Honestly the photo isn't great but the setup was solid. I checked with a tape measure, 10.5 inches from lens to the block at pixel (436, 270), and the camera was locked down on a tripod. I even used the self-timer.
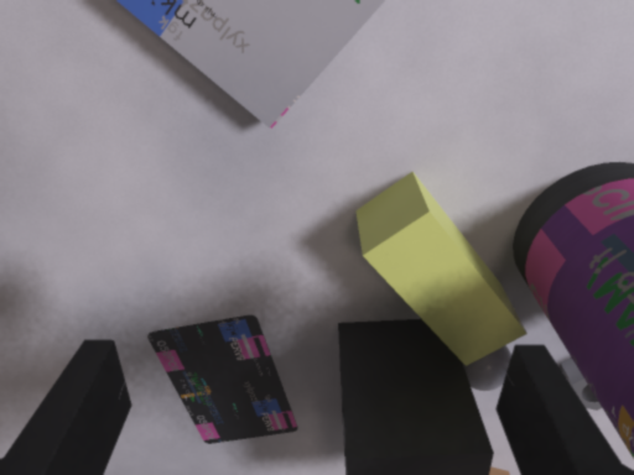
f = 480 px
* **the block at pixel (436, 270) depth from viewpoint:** 10.5 inches
